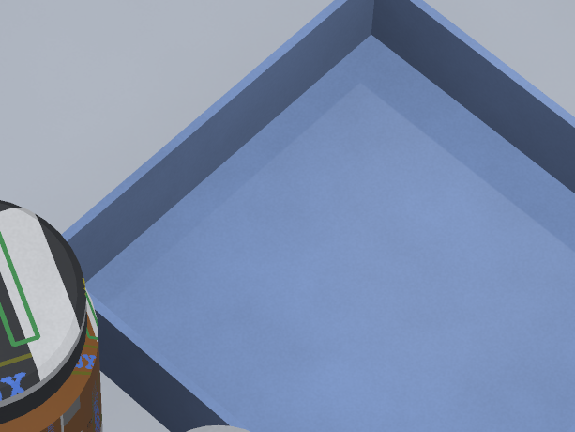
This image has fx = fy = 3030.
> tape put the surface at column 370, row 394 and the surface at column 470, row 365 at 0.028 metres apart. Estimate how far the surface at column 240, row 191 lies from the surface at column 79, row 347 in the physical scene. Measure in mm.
Approximately 137mm.
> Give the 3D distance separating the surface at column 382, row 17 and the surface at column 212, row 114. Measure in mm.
Approximately 67mm.
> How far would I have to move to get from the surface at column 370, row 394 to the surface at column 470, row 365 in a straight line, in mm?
28mm.
